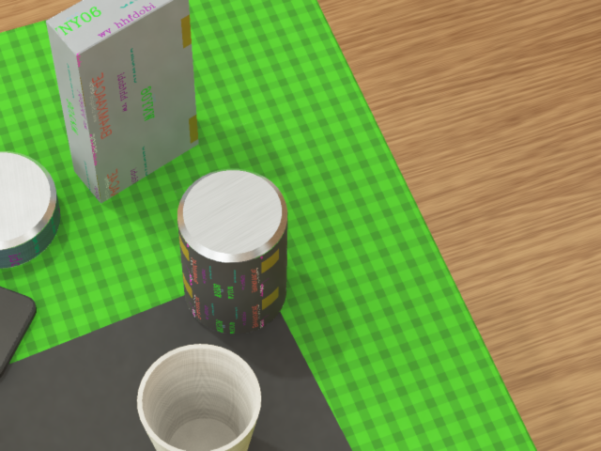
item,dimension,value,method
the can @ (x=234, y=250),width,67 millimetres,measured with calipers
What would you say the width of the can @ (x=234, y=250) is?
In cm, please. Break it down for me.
Real span = 6.7 cm, as given
There's nothing to calculate: the width is 6.7 cm.
